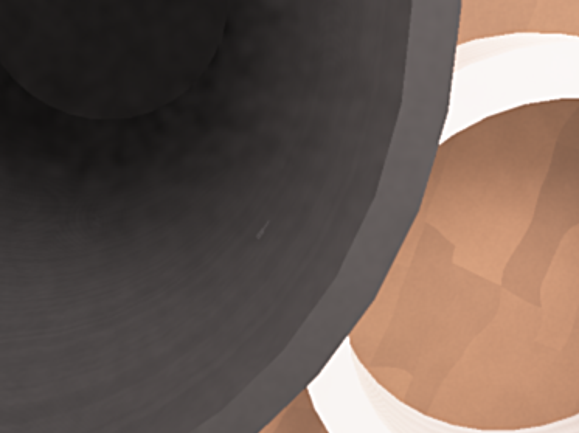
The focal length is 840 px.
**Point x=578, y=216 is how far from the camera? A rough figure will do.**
Around 17 centimeters

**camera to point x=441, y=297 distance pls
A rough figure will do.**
Around 18 centimeters

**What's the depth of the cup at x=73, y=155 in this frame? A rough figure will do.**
Around 14 centimeters

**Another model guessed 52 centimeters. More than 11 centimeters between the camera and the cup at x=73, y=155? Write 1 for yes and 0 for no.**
1

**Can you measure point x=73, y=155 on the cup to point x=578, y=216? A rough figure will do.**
Around 10 centimeters

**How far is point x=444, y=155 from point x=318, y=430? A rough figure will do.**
Around 6 centimeters

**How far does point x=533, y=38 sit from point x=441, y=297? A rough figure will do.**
Around 6 centimeters

